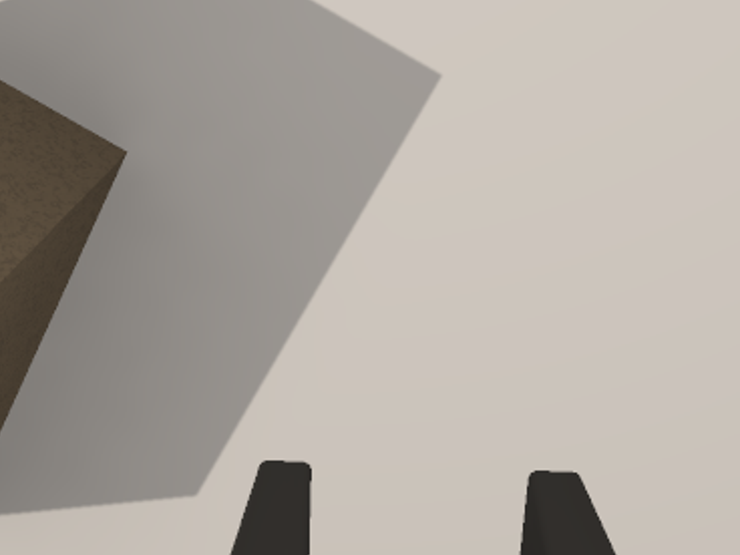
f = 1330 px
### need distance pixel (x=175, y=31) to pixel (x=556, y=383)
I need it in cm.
7.1 centimetres

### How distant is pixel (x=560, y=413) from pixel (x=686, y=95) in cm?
4.9 centimetres

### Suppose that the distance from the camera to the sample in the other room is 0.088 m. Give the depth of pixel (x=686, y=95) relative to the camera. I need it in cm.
16.6 centimetres

